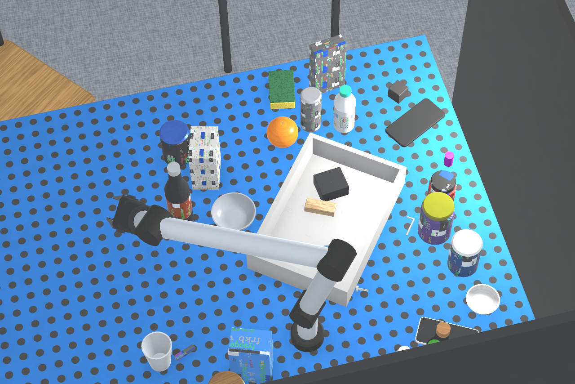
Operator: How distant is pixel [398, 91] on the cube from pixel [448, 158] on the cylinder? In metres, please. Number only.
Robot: 0.24
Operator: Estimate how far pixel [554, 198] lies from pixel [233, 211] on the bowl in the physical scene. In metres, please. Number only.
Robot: 0.78
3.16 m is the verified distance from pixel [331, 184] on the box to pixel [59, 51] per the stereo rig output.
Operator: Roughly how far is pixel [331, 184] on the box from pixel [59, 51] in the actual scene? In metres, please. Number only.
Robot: 3.16
